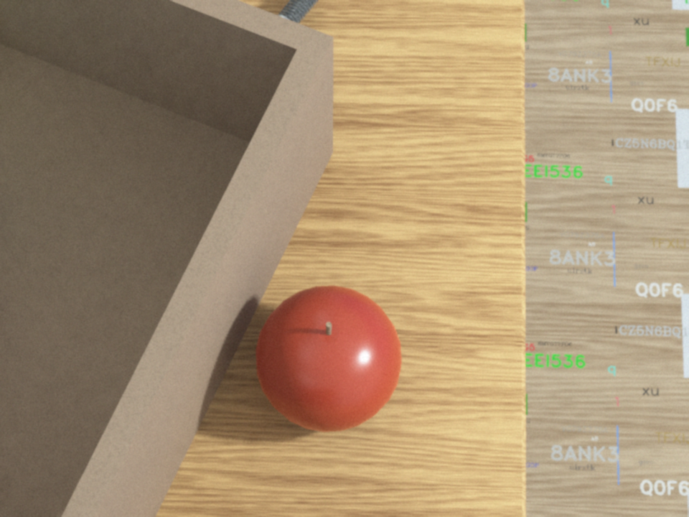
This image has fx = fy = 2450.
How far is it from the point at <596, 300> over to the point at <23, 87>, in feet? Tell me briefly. approx 3.2 ft
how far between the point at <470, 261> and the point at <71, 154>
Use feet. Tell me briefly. approx 0.7 ft
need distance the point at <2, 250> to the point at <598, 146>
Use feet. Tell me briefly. Just about 3.5 ft.
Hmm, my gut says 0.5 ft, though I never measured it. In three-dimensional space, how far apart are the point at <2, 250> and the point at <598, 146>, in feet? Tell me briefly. ~3.5 ft
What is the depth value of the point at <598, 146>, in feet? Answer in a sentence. The camera is 7.3 ft from the point at <598, 146>.
